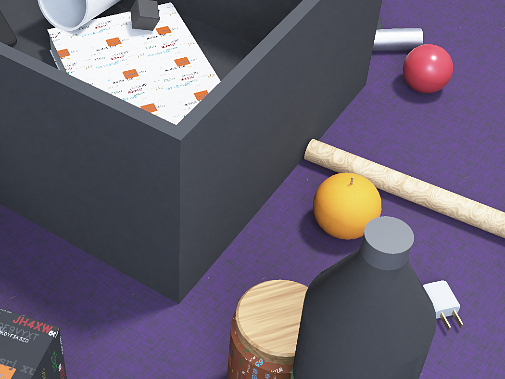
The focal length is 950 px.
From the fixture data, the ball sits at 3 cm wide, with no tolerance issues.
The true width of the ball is 3 cm.
